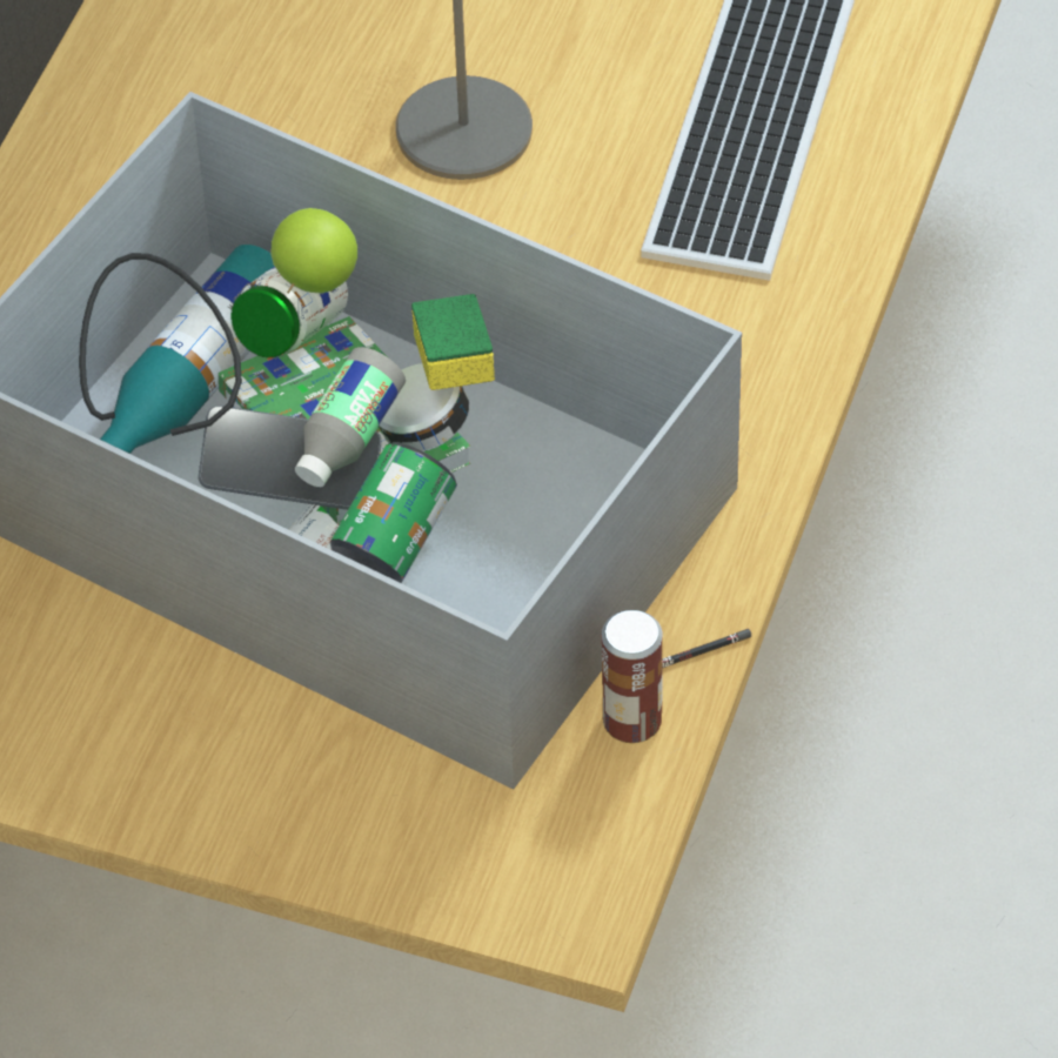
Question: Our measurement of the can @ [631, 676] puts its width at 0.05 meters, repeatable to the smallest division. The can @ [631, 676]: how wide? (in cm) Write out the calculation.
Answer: Real size = 5.0 cm (given)
So the width is 5.0 cm.
